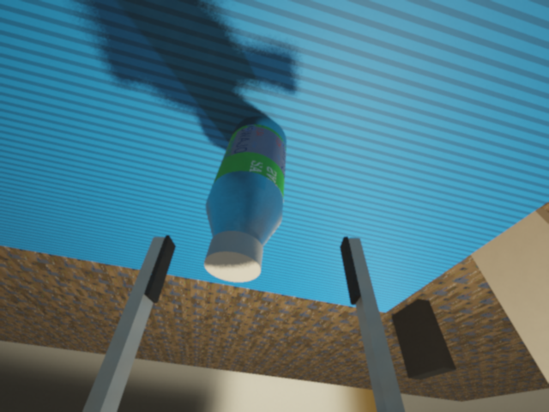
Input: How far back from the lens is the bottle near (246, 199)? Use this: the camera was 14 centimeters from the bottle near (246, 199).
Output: 14 centimeters
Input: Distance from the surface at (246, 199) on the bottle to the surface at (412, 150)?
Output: around 17.2 centimeters
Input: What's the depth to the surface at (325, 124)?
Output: around 21 centimeters
